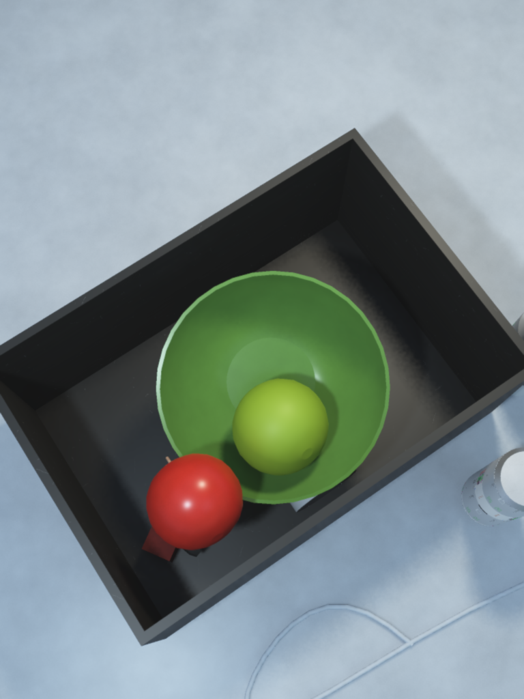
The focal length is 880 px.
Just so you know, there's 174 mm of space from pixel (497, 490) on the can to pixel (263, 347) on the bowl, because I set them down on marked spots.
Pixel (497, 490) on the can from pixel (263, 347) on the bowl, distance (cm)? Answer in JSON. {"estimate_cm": 17.4}
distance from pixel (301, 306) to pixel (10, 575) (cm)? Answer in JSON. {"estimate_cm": 27.8}
